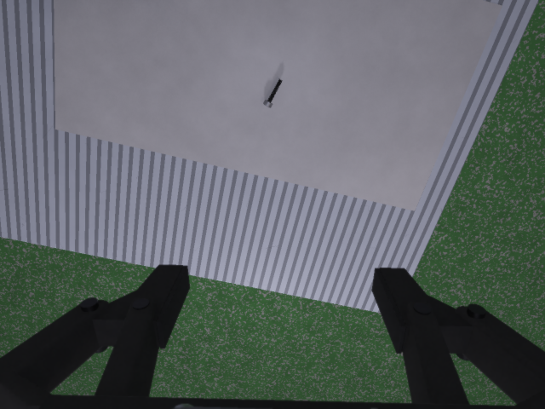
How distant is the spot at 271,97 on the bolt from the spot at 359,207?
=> around 0.16 m
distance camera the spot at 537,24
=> around 0.97 m
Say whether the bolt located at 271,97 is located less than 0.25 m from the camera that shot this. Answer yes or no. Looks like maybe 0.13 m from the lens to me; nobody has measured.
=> no
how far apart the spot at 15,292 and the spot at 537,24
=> around 2.03 m
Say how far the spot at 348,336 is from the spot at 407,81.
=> around 1.27 m
